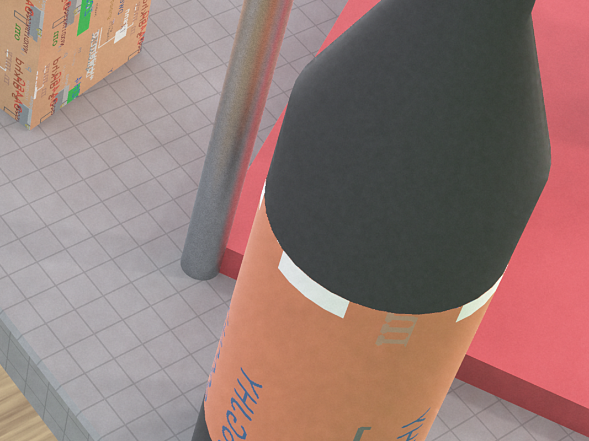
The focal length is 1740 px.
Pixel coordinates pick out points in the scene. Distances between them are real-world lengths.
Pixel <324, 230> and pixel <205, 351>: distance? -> approximately 188 millimetres
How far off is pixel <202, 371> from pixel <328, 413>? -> approximately 126 millimetres
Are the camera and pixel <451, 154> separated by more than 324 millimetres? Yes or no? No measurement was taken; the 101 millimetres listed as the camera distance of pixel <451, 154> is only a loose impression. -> yes
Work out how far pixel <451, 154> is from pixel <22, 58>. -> approximately 276 millimetres
